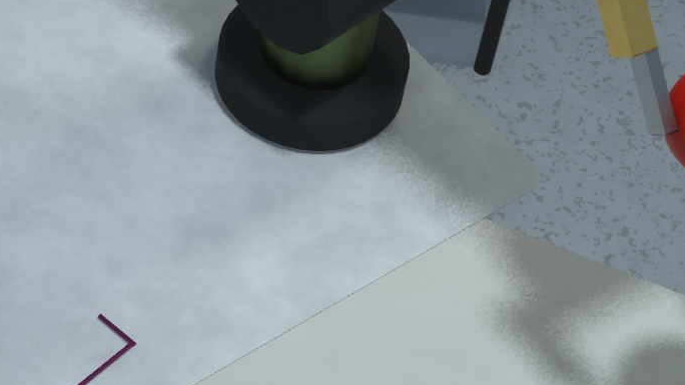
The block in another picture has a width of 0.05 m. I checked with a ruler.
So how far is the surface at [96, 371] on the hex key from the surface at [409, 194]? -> 0.26 m
